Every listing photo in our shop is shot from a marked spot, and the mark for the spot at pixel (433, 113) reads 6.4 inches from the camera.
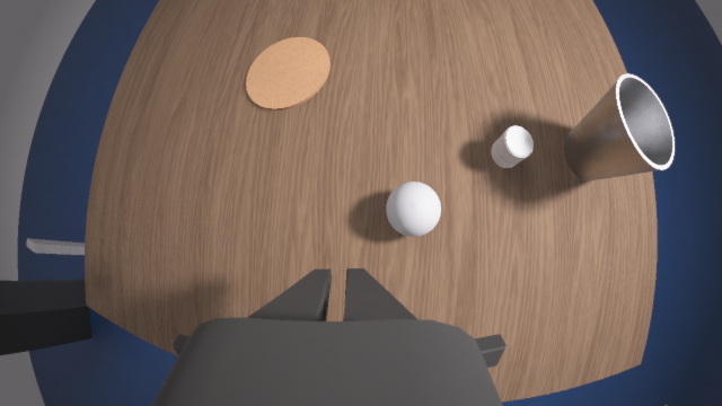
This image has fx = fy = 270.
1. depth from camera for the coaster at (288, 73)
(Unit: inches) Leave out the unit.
6.9
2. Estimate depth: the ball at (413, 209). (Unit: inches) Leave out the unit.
5
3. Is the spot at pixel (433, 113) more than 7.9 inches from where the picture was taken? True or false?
false
